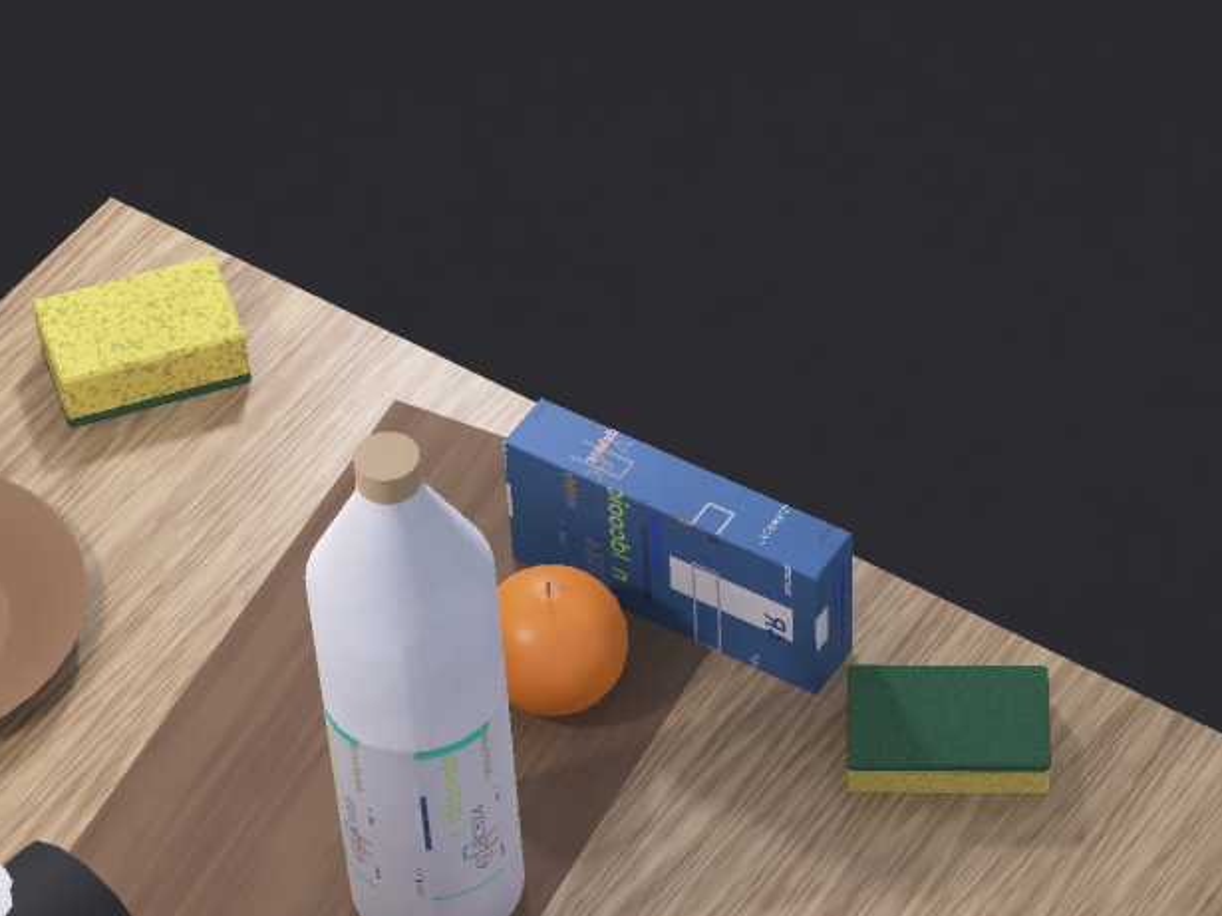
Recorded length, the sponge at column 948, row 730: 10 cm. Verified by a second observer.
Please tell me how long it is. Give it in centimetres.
10cm
